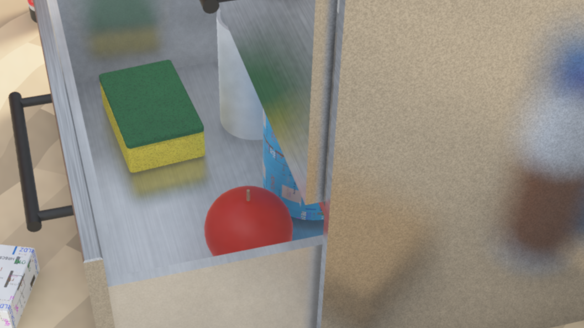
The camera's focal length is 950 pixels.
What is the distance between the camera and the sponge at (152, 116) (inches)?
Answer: 33.4
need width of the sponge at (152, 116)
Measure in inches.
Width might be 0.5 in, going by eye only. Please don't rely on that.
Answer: 3
